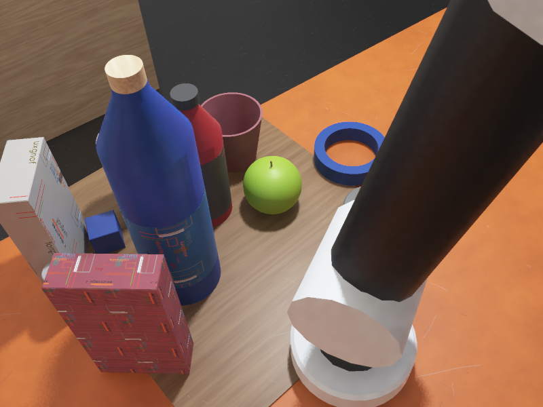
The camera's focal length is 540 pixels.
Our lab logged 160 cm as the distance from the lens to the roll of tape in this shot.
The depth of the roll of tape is 160 cm.
